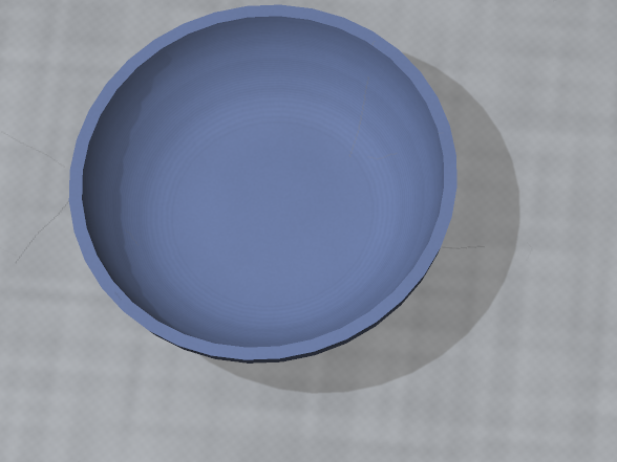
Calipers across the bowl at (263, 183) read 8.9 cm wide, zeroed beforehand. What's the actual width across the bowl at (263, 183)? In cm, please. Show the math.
Real span ≈ 8.9 cm (from the question)
So the width is 8.9 cm.
